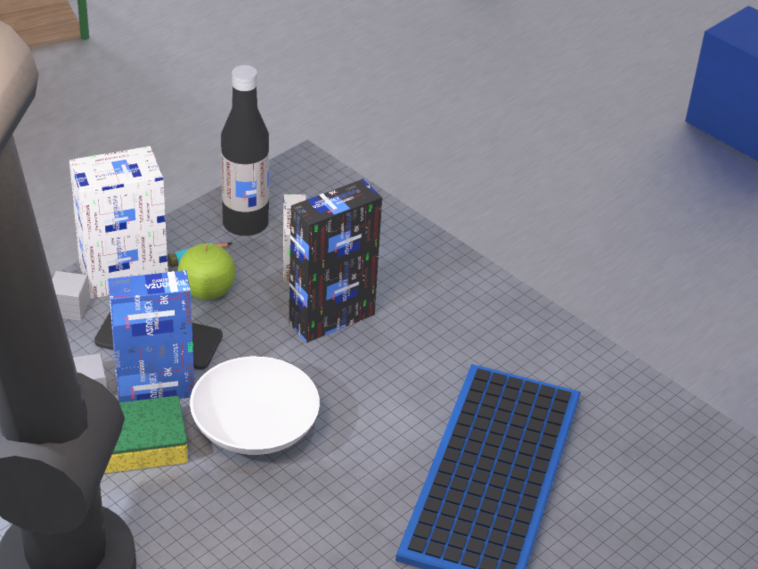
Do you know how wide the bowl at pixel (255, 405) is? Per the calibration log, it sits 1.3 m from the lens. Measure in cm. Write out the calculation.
Depth: about 130.0 cm (as stated)
Opposite edges: (190, 405), (319, 405)
Apparent size = 319 - 190 = 129 px
Focal length: about 1580 px
Real size = depth * apparent size / focal length = 130.0 * 129 / 1580 = 10.6 cm
